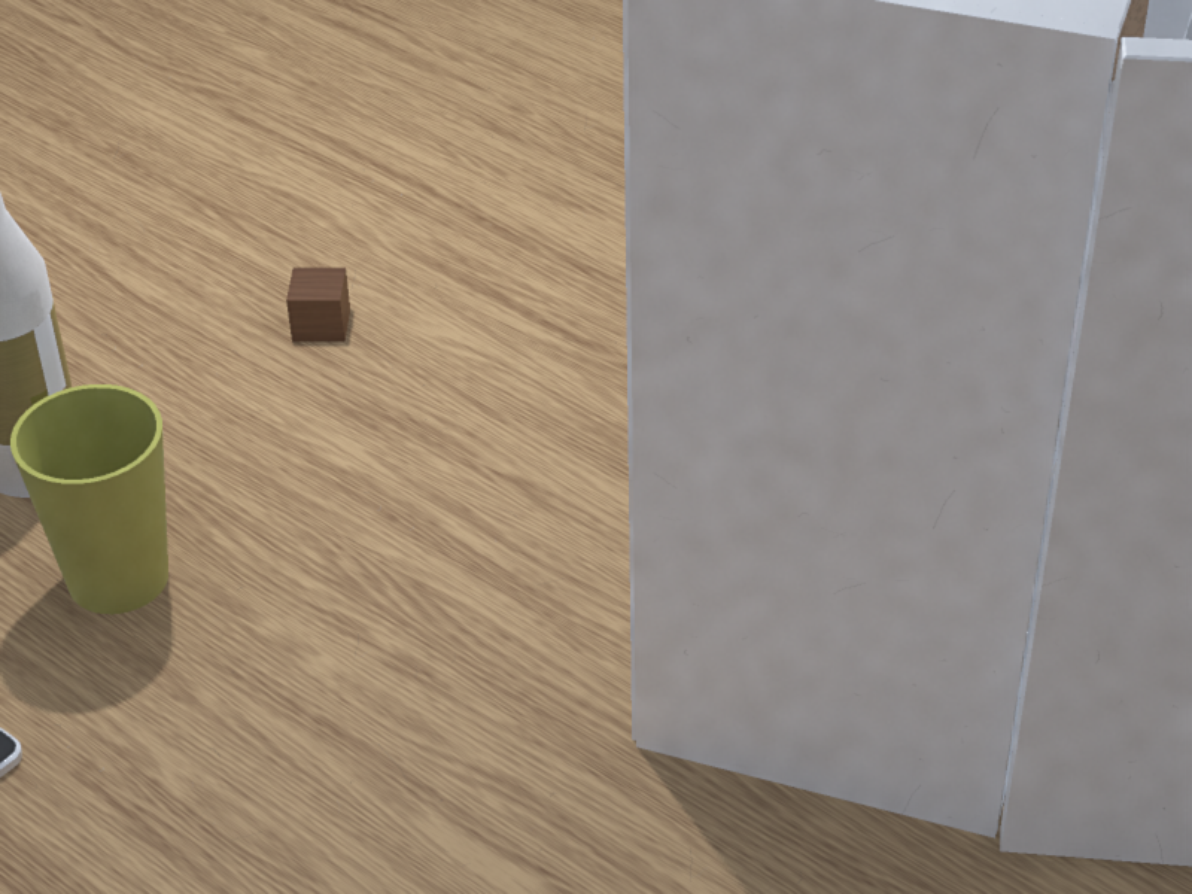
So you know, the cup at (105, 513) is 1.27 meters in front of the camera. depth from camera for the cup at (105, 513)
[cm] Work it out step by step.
Depth ≈ 127.0 cm (as stated)
Answer: 127.0 cm
